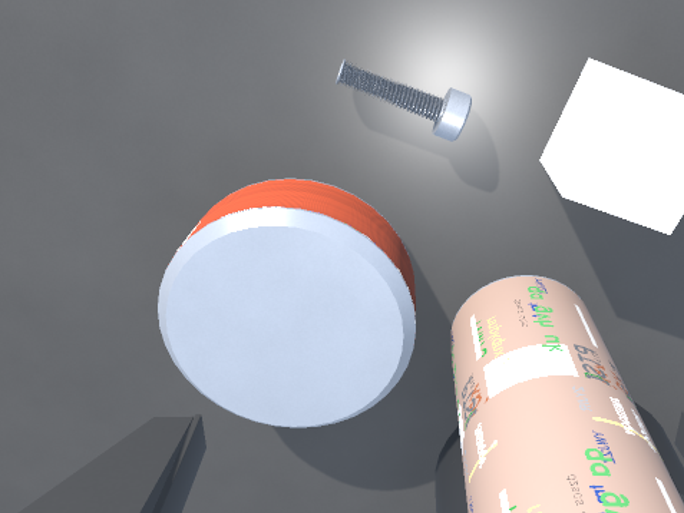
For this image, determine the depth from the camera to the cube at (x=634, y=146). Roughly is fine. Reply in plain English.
Estimated at 0.17 m.

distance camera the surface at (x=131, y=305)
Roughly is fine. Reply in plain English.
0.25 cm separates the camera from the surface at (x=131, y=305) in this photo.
Roughly 0.25 m. The 0.25 cm figure must have the wrong number or unit.

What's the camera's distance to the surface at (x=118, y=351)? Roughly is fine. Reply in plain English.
I'd estimate 0.26 m.

